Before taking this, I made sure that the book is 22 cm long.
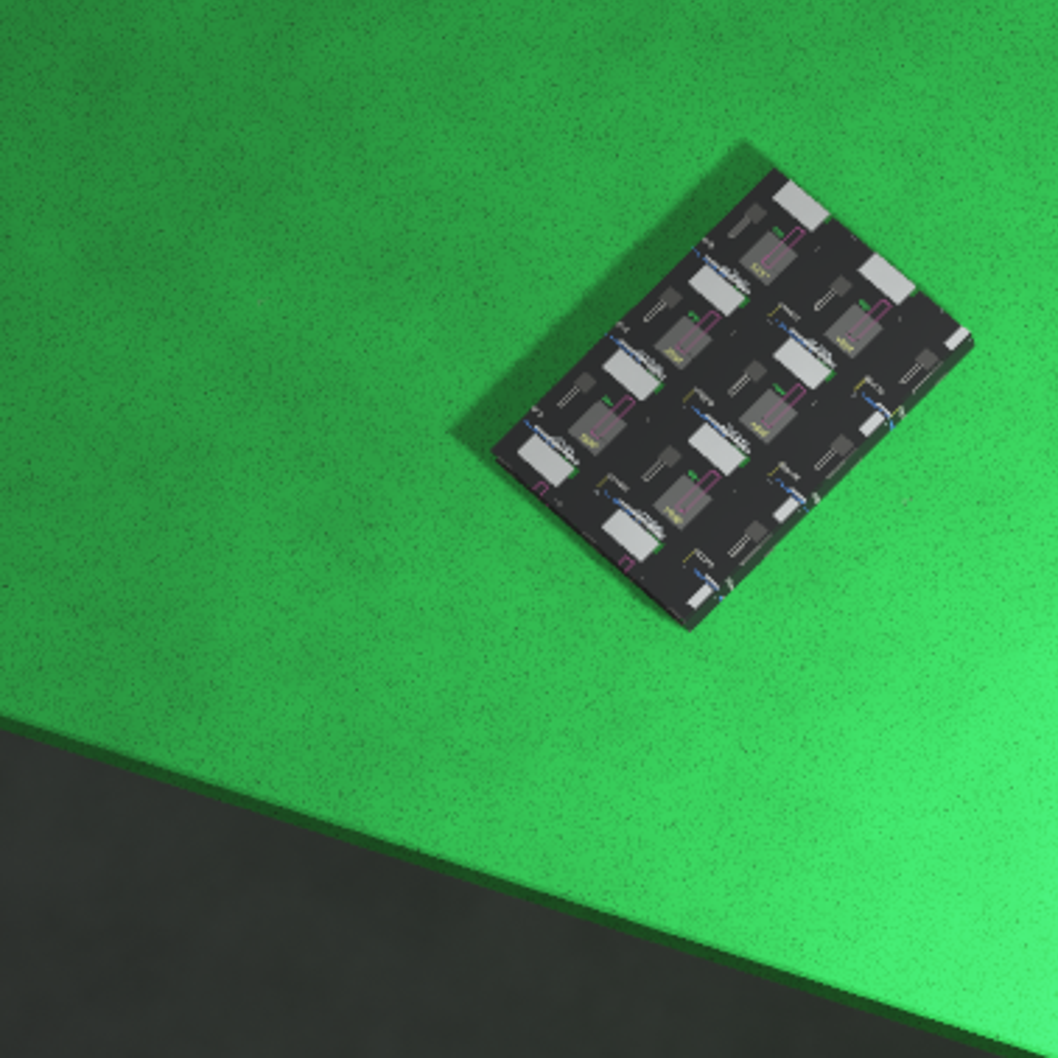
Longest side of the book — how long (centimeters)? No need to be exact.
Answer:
22 cm
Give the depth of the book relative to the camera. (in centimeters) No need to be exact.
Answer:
about 417 cm
